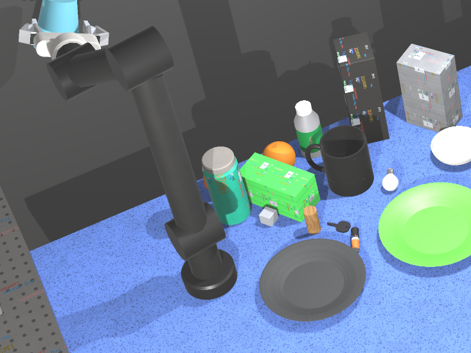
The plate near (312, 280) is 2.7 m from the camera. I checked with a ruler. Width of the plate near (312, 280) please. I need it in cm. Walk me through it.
Depth: about 270.0 cm (given)
Edges: (262, 296), (363, 263)
Size in the image = sqrt((363 - 262)^2 + (296 - 263)^2) = 106 px
Focal length: about 1520 px
Real size = depth * size in the image / focal length = 270.0 * 106 / 1520 = 18.8 cm
